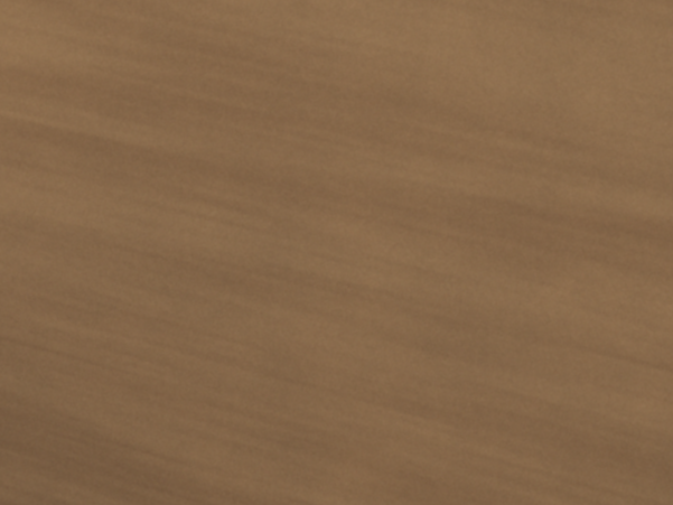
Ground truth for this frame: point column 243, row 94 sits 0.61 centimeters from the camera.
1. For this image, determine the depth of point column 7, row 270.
27.1 centimeters
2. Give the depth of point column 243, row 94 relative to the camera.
I think there's been a mix-up: it looks like 23.5 centimeters, not 0.61 centimeters.
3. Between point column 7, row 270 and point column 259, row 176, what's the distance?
5.3 centimeters
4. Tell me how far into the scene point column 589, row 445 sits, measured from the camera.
24.2 centimeters
